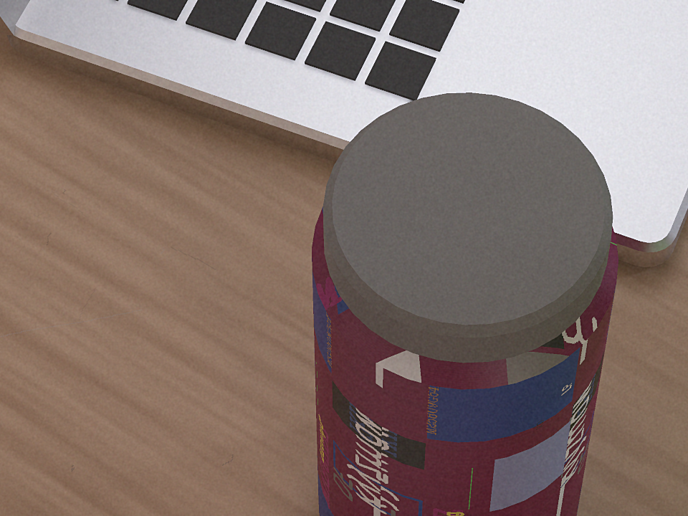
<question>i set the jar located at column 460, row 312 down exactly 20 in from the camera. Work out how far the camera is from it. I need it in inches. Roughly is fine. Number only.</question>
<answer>20</answer>
